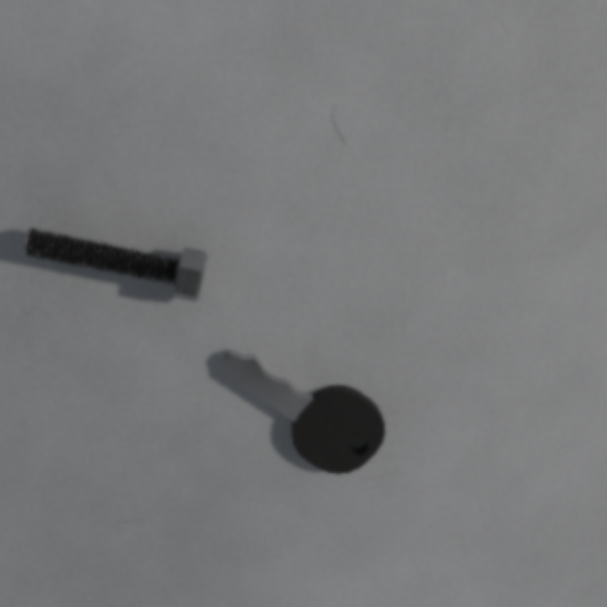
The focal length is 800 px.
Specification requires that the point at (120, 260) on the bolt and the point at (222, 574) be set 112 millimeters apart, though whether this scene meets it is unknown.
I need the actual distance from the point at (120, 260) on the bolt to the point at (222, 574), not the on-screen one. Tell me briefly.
About 83 millimeters, straight-line.
